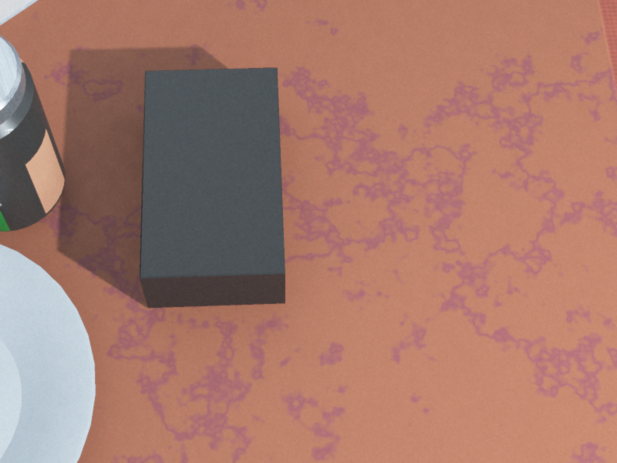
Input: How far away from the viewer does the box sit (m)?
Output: 0.643 m
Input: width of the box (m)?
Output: 0.082 m
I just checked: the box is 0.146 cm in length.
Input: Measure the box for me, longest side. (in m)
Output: Roughly 0.146 m. The 0.146 cm figure must have the wrong number or unit.
